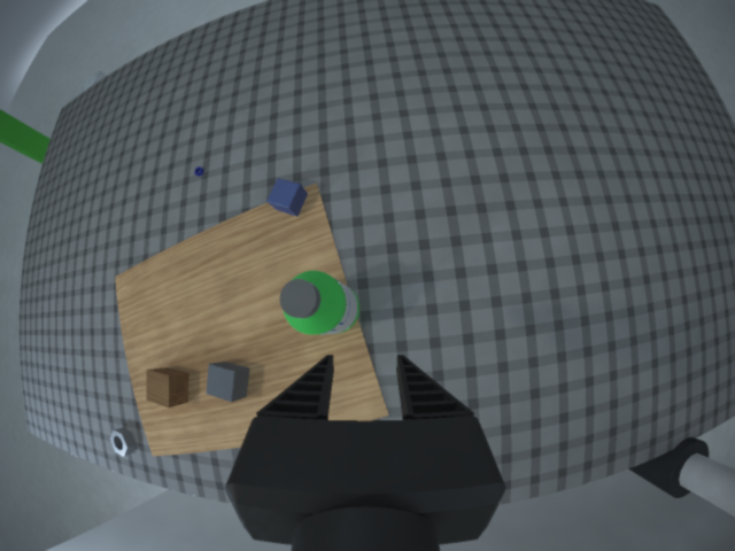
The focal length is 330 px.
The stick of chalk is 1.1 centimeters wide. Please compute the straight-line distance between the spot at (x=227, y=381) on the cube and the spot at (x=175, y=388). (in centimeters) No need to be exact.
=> The 3D distance between the spot at (x=227, y=381) on the cube and the spot at (x=175, y=388) comes to 9 centimeters.
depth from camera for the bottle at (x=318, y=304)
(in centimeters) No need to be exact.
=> The bottle at (x=318, y=304) is at a depth of 25 centimeters.
